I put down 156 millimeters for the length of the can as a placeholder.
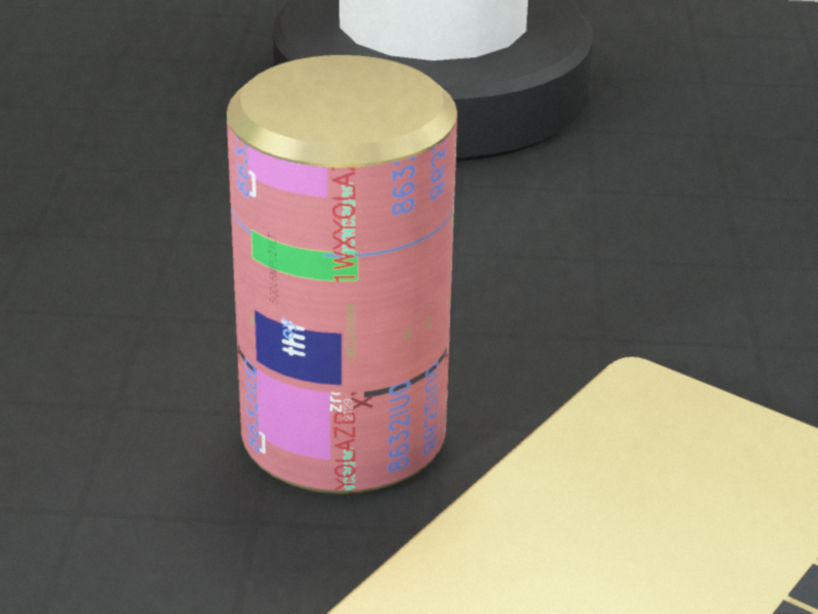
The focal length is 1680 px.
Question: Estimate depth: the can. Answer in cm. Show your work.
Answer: True size ≈ 13.3 cm
Endpoints: (342, 55), (342, 493)
Size in the image = 493 - 55 = 438 px
Depth = focal length * true size / size in the image = 1680 * 13.3 / 438 = 51.0 cm
